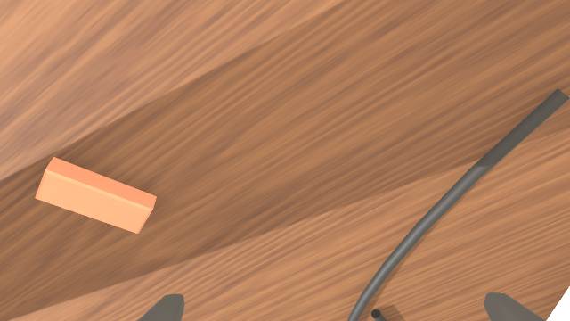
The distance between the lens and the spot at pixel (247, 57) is 15.2 cm.
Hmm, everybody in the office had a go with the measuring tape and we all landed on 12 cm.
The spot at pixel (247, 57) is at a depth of 12 cm.
